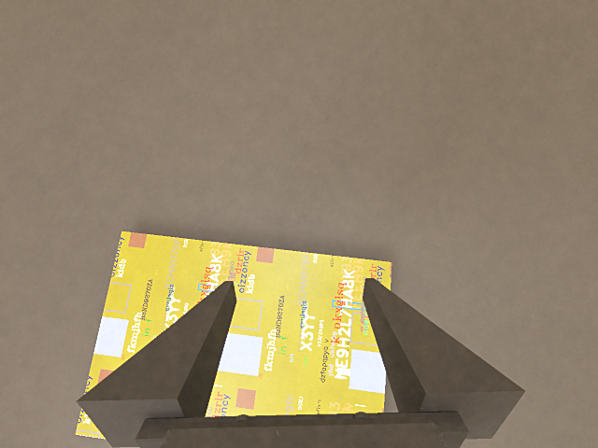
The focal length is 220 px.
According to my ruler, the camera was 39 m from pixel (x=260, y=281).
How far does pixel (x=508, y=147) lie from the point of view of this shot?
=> 0.197 m
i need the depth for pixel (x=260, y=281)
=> That 39 m doesn't fit this picture. I'd estimate 0.176 m.
